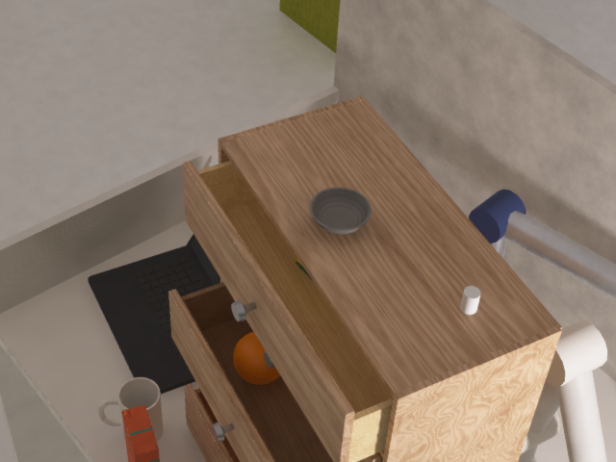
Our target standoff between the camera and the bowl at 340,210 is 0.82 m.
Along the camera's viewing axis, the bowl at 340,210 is 1.42 m out.
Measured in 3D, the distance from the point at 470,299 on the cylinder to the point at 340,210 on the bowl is 0.23 m.
